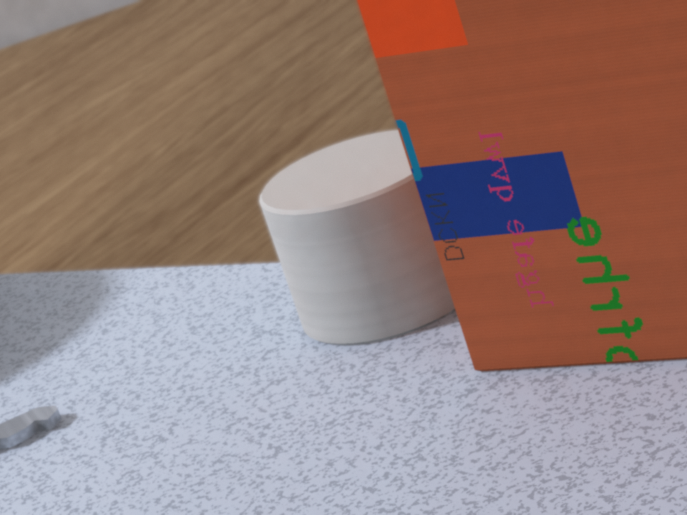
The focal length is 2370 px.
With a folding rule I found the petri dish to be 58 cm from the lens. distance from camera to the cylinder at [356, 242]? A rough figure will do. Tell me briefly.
The depth is 45 cm.
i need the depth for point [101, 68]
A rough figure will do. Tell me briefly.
Roughly 357 cm.
